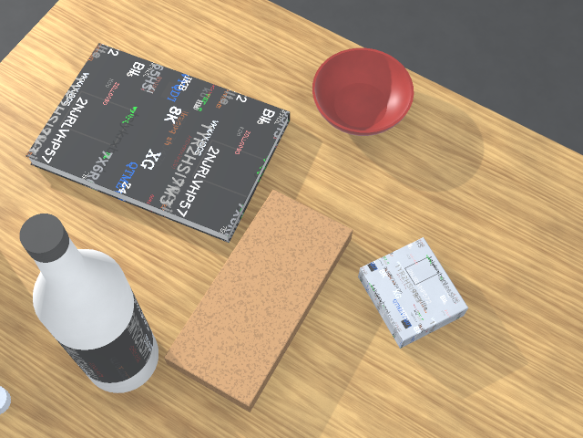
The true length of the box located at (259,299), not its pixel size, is 0.22 m.
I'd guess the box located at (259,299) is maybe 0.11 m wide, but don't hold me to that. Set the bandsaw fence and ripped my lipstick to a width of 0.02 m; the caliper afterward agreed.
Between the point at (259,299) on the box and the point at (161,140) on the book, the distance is 0.22 m.
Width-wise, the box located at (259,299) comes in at 0.1 m.
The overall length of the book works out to 0.25 m.
